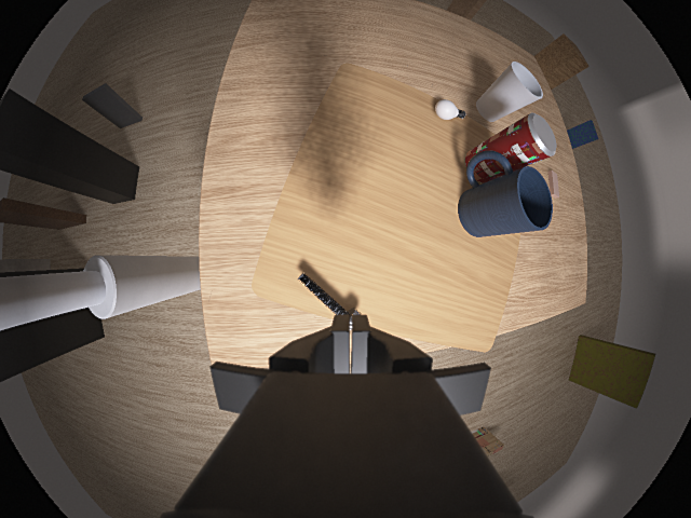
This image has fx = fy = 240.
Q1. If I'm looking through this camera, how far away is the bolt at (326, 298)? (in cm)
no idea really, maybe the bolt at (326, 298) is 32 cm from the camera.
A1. 24.5

